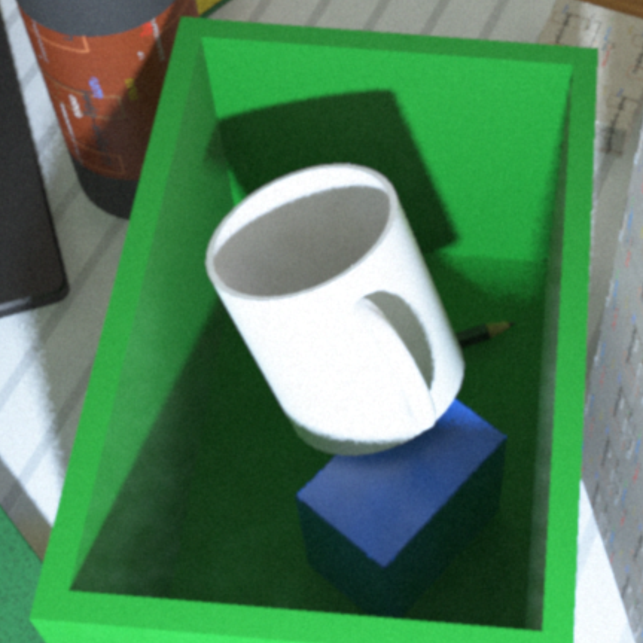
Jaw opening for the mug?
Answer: roughly 3.3 inches
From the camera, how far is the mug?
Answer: roughly 23.1 inches
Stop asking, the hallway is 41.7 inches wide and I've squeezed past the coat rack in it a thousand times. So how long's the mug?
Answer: roughly 5.2 inches
